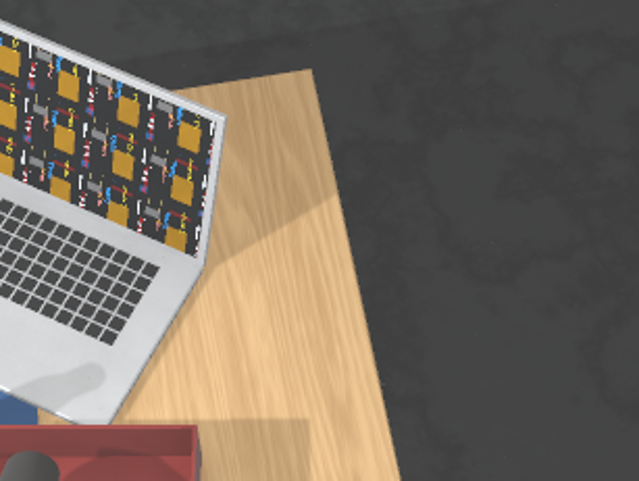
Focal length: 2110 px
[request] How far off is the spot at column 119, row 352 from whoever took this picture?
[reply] 2.35 meters
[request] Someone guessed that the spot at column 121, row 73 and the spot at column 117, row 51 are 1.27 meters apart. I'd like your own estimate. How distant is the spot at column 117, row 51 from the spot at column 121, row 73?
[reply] 1.31 meters
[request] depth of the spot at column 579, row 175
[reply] 3.45 meters
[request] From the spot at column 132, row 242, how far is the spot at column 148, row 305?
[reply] 0.08 meters
